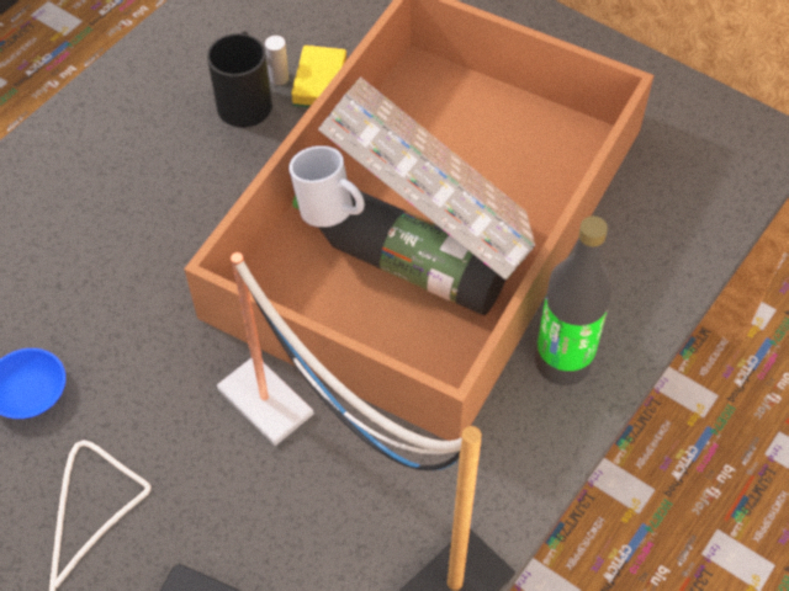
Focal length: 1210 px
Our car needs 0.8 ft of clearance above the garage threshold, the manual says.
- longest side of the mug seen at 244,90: 0.5 ft.
